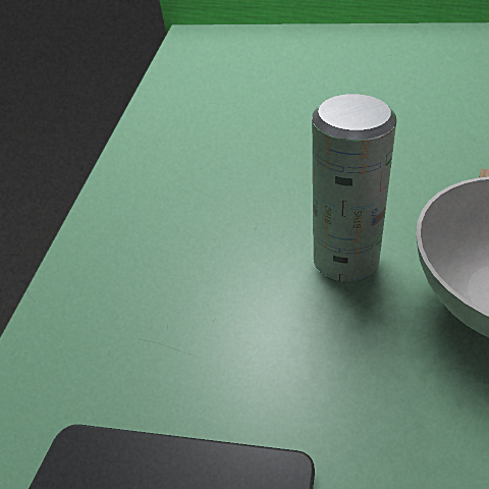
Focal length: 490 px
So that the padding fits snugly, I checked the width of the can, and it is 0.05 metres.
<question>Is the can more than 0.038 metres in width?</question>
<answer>Yes</answer>
